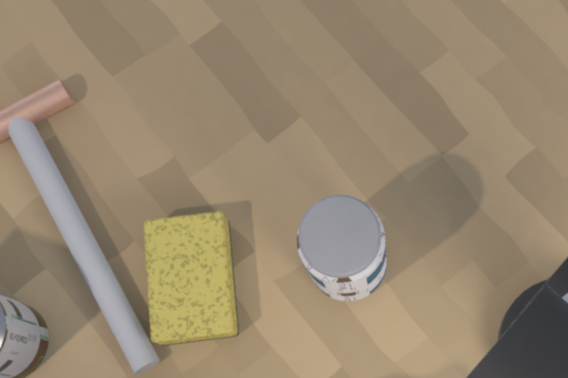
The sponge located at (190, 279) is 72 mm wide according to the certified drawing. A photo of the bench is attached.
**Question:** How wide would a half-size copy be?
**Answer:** 36 mm.

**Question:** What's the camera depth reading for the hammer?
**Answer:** 850 mm.

